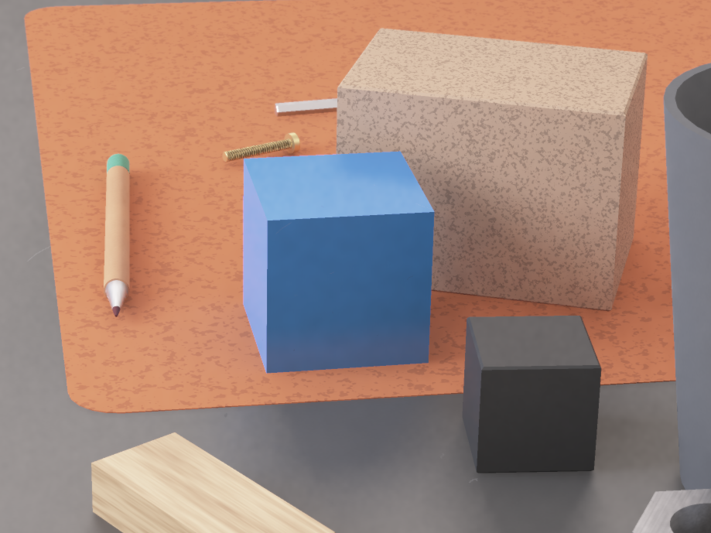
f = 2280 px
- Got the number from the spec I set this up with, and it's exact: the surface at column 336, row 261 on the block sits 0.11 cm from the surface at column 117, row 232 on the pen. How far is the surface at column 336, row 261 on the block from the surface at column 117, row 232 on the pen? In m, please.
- It looks closer to 0.113 metres, so I'd double-check that 0.11 cm.
